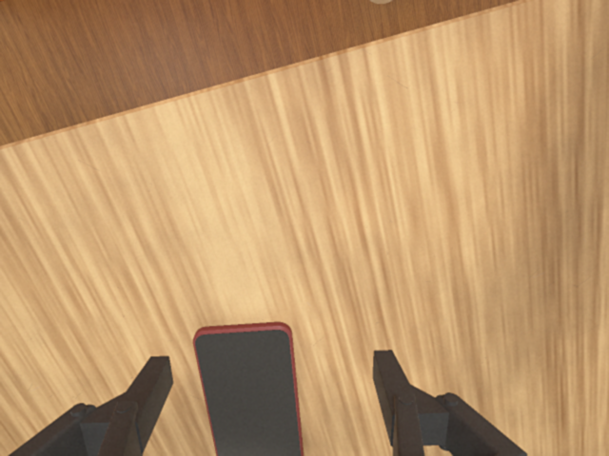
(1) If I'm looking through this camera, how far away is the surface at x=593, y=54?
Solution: roughly 8 inches
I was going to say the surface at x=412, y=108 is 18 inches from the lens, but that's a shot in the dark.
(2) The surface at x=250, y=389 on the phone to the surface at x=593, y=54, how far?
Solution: roughly 12 inches
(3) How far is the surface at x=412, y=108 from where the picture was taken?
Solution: roughly 9 inches
